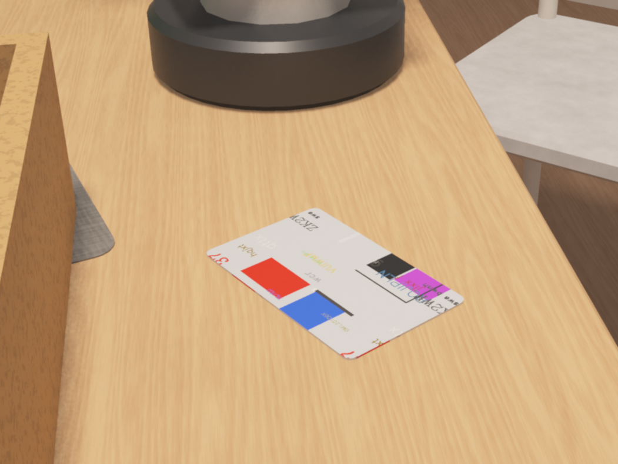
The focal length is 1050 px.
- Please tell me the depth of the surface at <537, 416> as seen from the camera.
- About 31.3 cm.
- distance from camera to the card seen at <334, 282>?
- About 37.6 cm.
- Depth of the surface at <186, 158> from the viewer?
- About 46.5 cm.
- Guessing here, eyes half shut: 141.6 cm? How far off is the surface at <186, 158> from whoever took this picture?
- About 46.5 cm.
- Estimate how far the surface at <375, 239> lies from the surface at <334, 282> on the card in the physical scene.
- About 3.4 cm.
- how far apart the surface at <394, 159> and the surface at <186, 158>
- About 9.2 cm.
